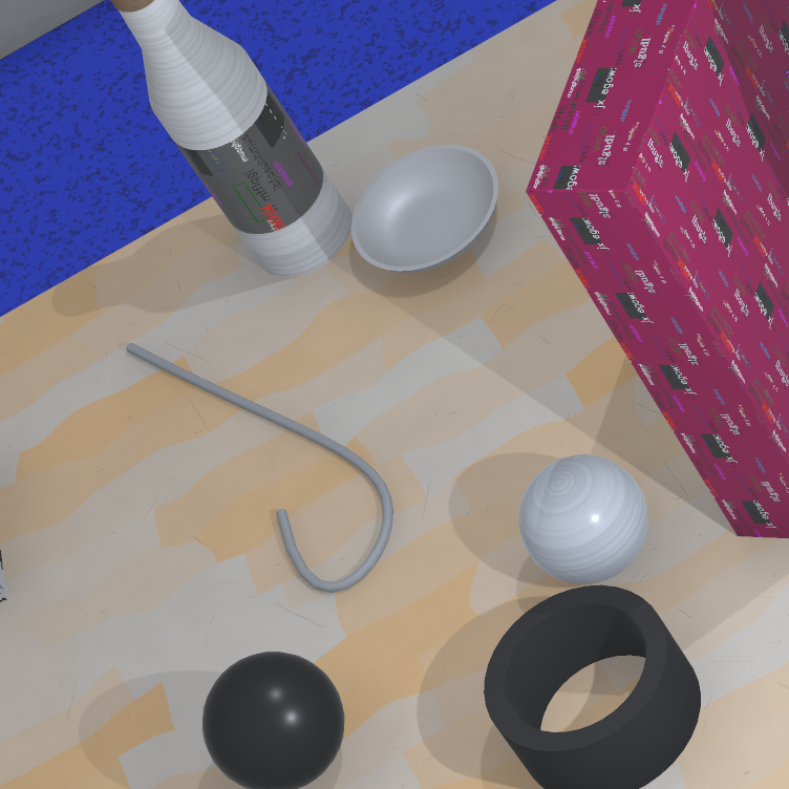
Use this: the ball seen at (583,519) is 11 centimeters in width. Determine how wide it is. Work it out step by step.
True size ≈ 11.0 cm (your figure)
Answer: 11.0 cm
